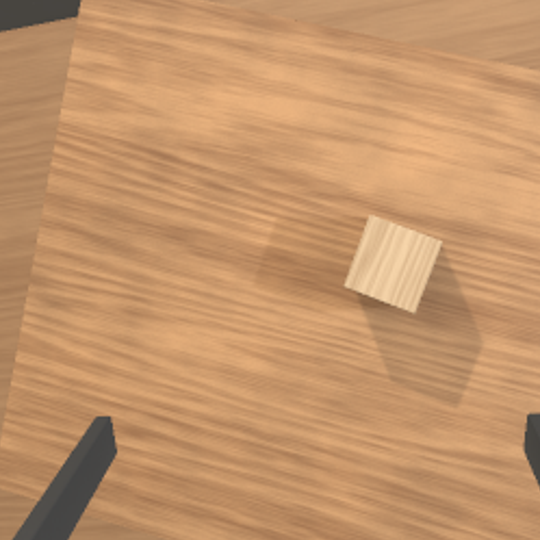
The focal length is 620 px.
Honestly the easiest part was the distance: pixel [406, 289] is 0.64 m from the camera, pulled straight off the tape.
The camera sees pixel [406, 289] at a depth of 0.64 m.
